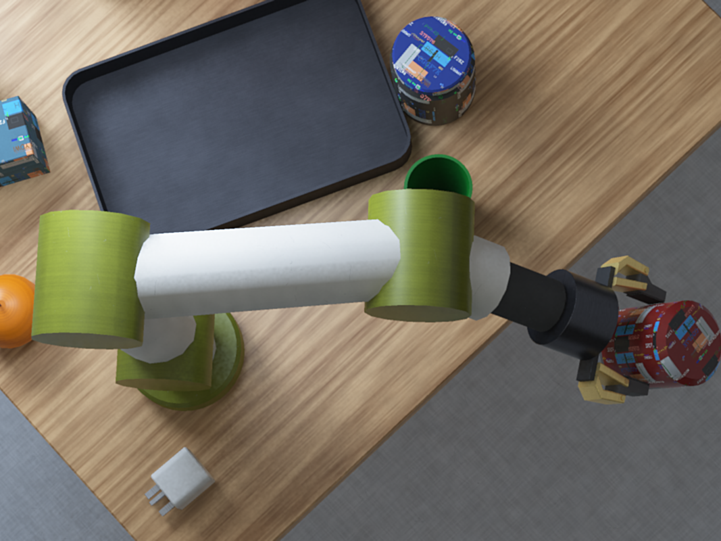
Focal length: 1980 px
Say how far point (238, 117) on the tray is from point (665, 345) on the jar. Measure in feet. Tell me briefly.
Straight line: 1.7 feet.
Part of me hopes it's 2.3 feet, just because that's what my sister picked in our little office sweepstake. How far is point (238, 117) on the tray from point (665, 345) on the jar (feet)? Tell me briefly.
1.7 feet or so.
